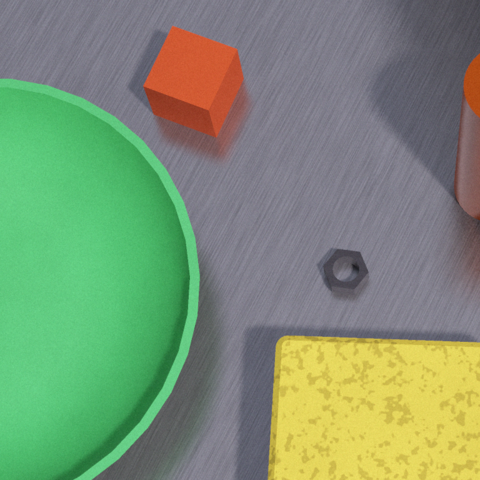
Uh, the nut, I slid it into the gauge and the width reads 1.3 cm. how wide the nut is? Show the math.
Actual size = 1.3 cm (your figure)
So the width is 1.3 cm.
